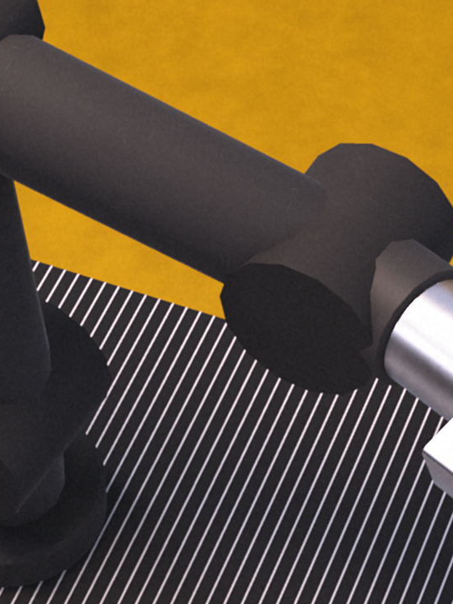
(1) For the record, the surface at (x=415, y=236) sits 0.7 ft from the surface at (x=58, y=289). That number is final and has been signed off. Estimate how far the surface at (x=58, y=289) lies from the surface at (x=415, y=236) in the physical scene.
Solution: 0.7 ft.
